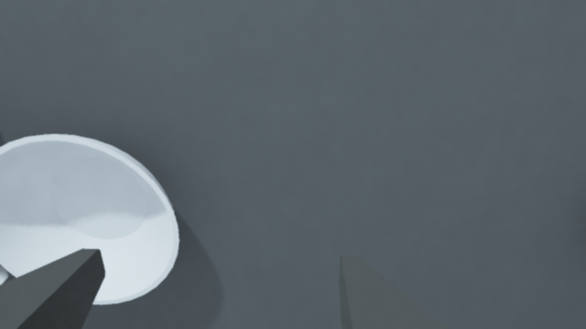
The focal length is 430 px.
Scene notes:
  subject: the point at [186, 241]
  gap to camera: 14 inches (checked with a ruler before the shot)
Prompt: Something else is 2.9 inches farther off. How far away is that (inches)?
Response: 16.9 inches

